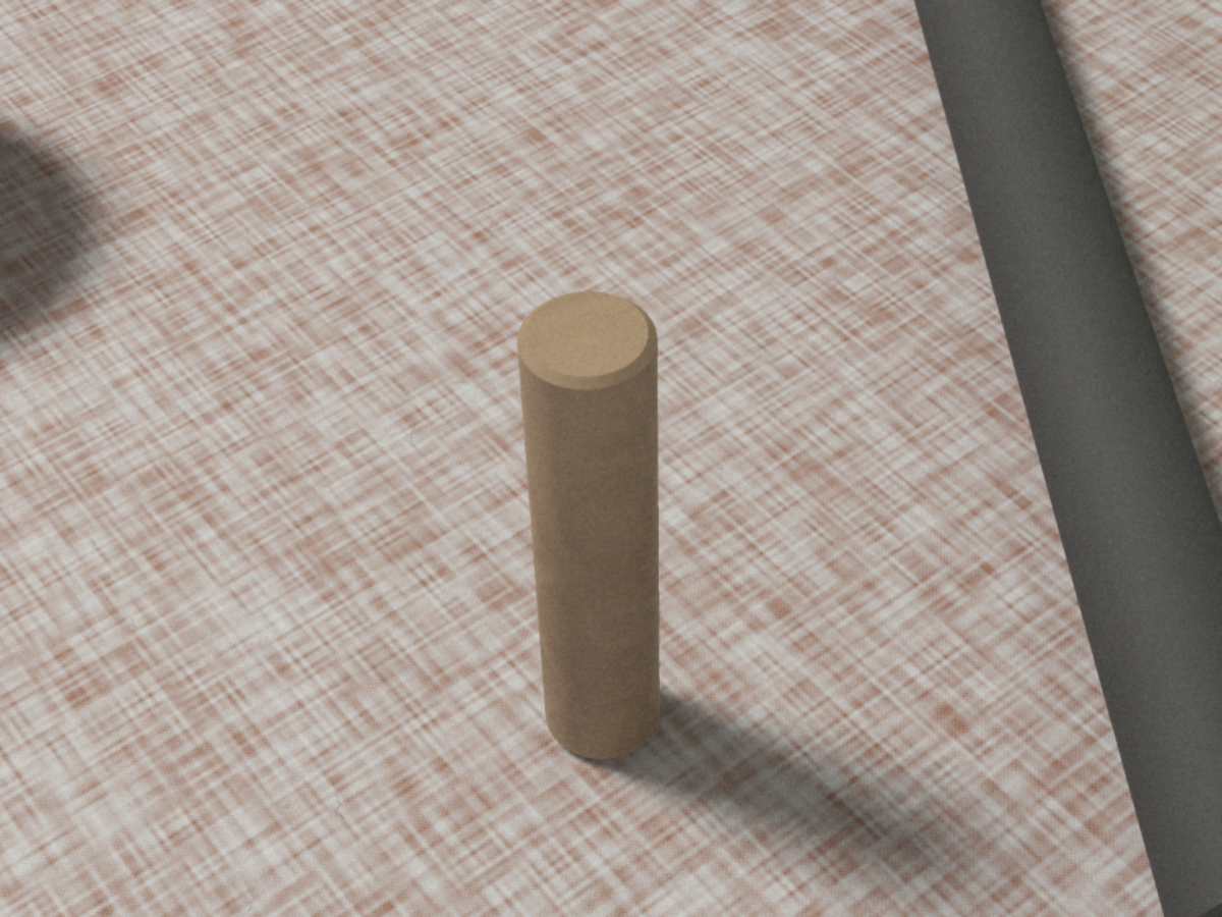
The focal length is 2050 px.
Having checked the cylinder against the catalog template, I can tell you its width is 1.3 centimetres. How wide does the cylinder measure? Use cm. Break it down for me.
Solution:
True span ~ 1.3 cm (from the question)
Answer: 1.3 cm
